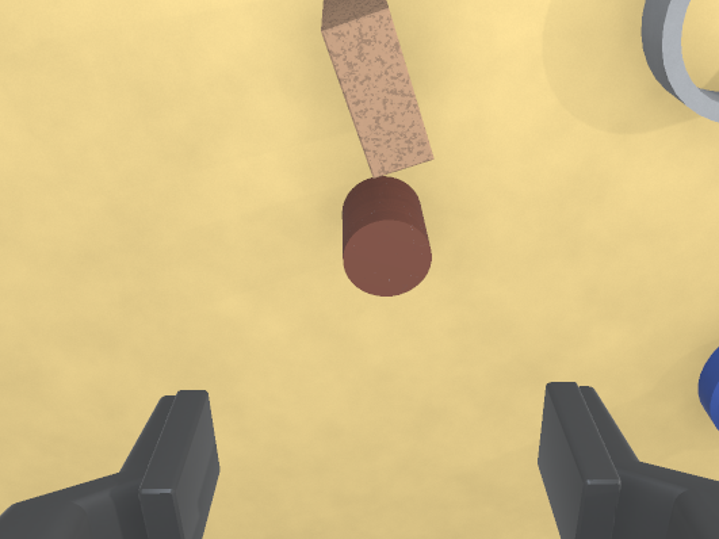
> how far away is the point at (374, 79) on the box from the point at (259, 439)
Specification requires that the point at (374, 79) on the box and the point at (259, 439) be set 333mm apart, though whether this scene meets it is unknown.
262mm
